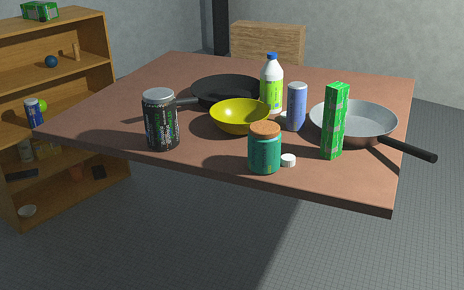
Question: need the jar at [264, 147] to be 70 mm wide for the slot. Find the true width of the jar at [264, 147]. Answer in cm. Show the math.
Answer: Depth ≈ 100.8 cm
Opposite edges: (247, 147), (280, 147)
Span in the image = 280 - 247 = 33 px
Focal length ≈ 430 px
True span = depth * span in the image / focal length = 100.8 * 33 / 430 = 7.7 cm
